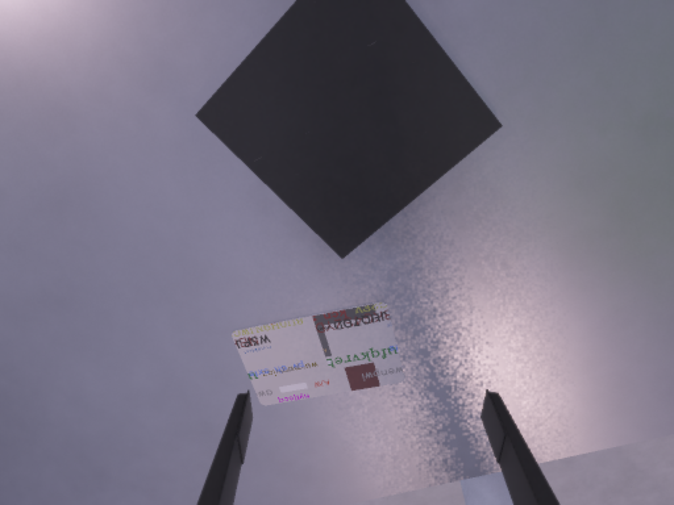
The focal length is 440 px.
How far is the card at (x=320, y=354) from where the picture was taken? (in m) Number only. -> 0.244
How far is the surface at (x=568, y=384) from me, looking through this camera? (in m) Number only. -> 0.247
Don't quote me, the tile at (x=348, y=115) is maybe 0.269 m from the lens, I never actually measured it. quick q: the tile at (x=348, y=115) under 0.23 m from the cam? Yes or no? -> Yes.
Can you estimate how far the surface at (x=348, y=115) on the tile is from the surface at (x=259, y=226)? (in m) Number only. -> 0.068
